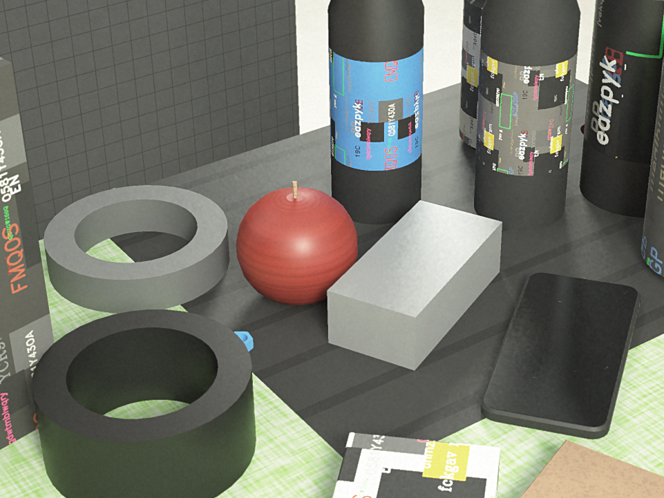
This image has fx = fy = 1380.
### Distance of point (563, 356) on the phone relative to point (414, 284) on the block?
around 3.6 inches

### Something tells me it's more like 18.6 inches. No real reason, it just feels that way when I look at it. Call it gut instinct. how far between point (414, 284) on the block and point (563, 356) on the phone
around 3.6 inches

